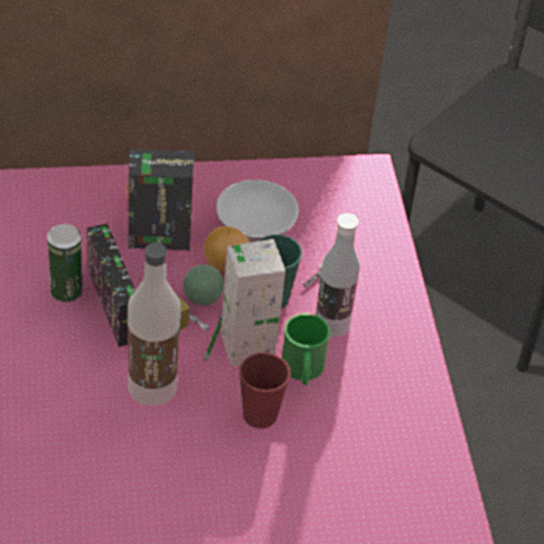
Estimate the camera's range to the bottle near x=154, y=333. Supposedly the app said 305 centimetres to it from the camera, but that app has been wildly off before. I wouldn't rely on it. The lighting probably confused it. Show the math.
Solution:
Actual size: about 7.2 cm
Opposite edges: (130, 323), (179, 325)
Size in pixels = sqrt((179 - 130)^2 + (325 - 323)^2) = 49 px
Focal length: about 1530 px
Distance = focal length * actual size / size in pixels = 1530 * 7.2 / 49 = 224.8 cm
